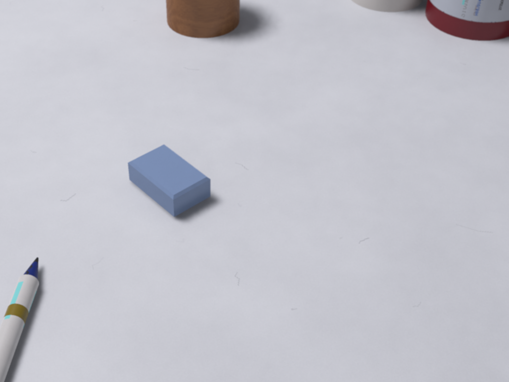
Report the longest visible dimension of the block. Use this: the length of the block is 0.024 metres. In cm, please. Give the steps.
Physical span ≈ 2.4 cm, as given
No estimate is needed, so the answer is 2.4 cm.
